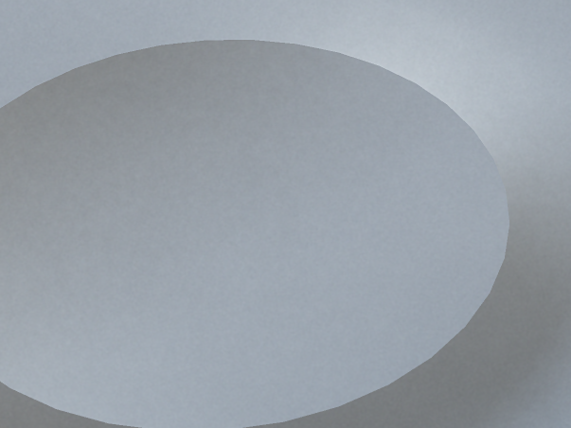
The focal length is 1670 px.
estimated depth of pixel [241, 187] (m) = 0.419
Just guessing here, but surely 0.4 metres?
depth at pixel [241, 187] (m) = 0.419
